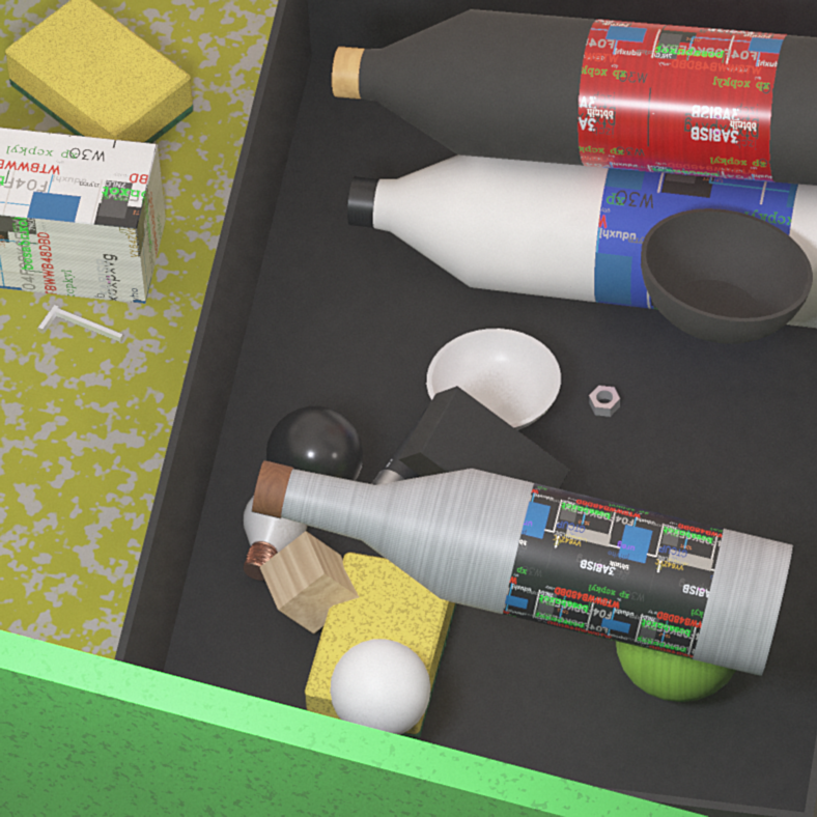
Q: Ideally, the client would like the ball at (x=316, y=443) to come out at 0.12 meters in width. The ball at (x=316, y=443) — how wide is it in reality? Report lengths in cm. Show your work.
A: Depth ≈ 335.8 cm
Edge pixels: (272, 430), (362, 448)
Apparent span = sqrt((362 - 272)^2 + (448 - 430)^2) = 92 px
Focal length ≈ 5740 px
Physical span = depth * apparent span / focal length = 335.8 * 92 / 5740 = 5.4 cm
